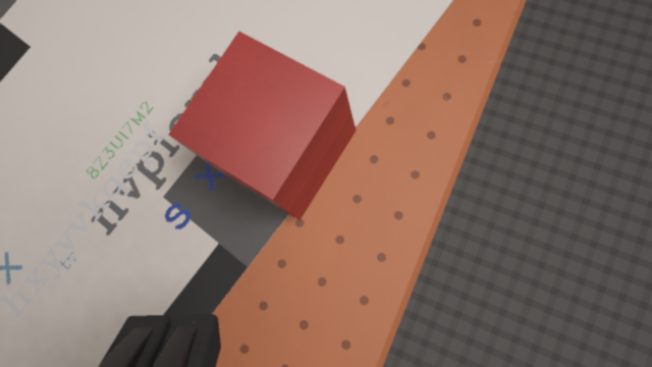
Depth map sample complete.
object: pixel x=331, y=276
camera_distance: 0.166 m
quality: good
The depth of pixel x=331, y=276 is 0.166 m.
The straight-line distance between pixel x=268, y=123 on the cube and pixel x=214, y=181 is 0.049 m.
